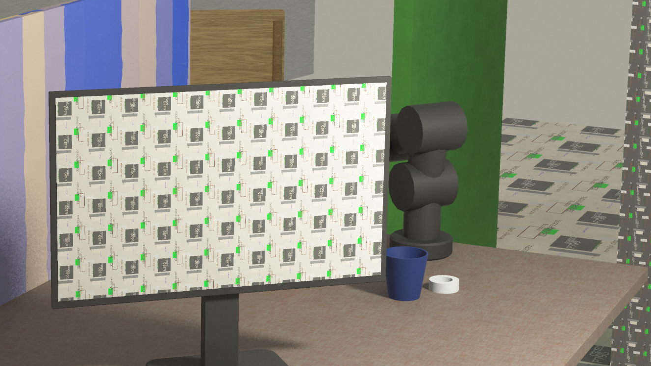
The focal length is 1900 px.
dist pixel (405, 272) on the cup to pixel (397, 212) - 1.31 m
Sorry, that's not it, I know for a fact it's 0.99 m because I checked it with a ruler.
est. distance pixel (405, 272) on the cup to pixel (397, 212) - 0.99 m
